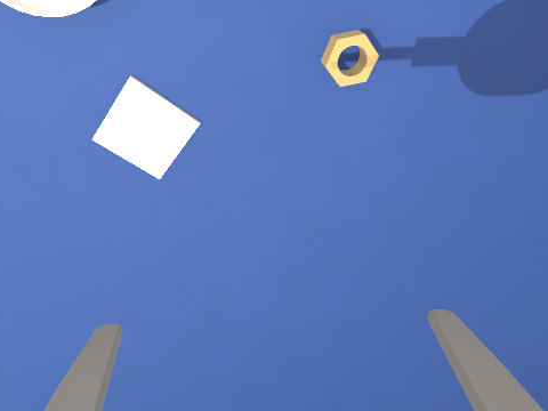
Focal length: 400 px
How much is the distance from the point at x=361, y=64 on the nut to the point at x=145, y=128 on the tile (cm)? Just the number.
19.8
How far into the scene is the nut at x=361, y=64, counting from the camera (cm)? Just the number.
34.8
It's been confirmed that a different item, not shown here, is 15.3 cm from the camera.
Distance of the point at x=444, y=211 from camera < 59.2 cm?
yes
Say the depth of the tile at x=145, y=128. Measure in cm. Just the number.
36.1
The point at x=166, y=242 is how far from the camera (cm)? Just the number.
43.7
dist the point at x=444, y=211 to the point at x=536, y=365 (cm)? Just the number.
36.2
